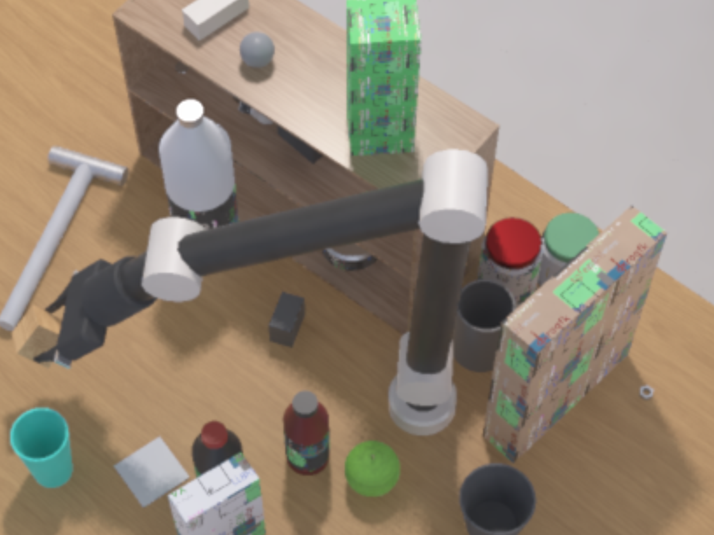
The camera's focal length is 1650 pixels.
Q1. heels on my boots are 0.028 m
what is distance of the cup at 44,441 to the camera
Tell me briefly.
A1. Roughly 2.05 m.

